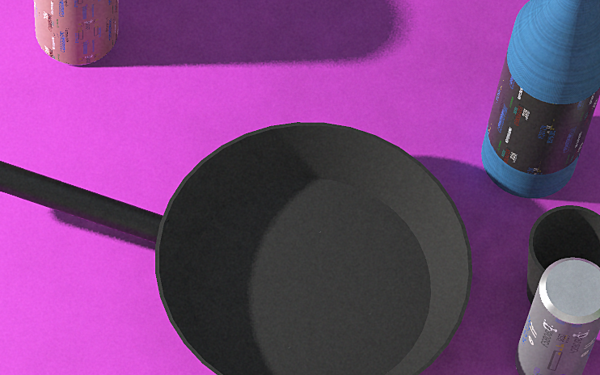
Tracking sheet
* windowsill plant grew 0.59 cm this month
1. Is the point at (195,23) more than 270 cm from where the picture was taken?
No
